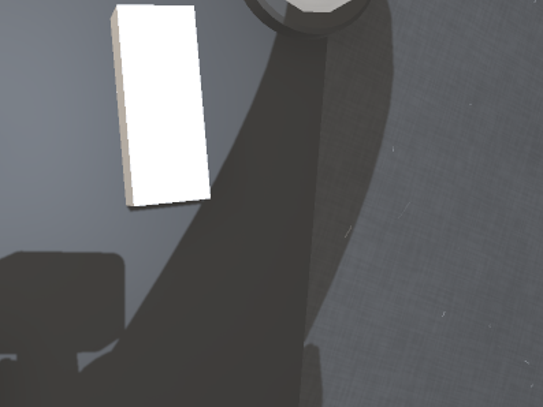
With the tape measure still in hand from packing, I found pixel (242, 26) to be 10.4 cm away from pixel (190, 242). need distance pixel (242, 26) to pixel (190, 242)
10.4 cm

